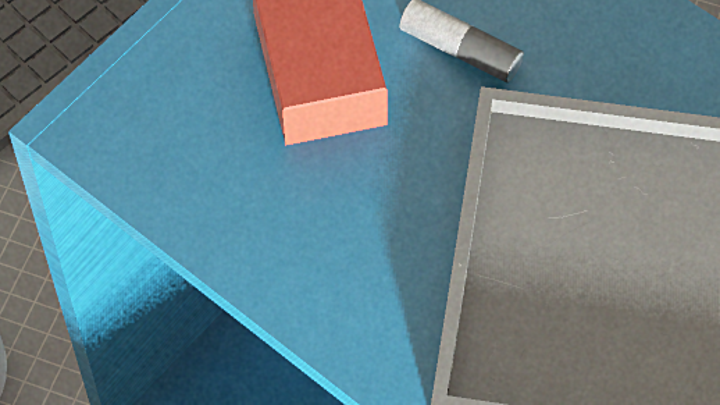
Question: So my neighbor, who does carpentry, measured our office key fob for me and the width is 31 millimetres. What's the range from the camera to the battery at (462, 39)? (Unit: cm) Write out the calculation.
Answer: Physical size ≈ 1.4 cm
Edges: (453, 54), (469, 23)
Size in the image = sqrt((469 - 453)^2 + (54 - 23)^2) = 35 px
Focal length ≈ 2150 px
Depth = focal length * physical size / size in the image = 2150 * 1.4 / 35 = 86.0 cm
